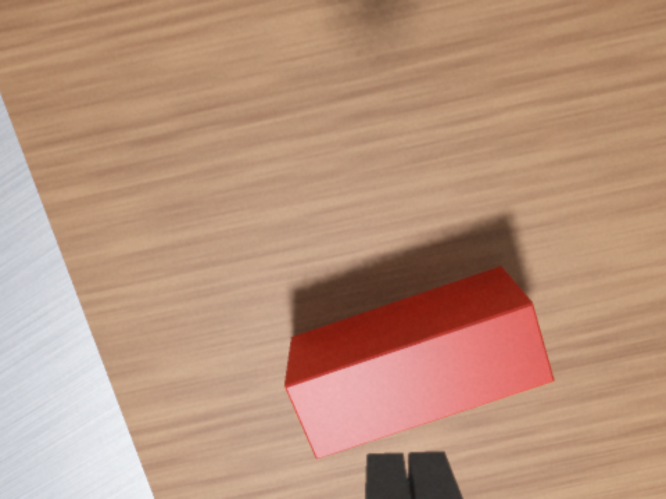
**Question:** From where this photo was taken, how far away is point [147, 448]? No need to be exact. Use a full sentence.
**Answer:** The distance between the lens and point [147, 448] is 0.28 m.

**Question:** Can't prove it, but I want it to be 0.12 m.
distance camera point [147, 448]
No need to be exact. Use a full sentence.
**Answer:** The distance from the camera to point [147, 448] is 0.28 m.

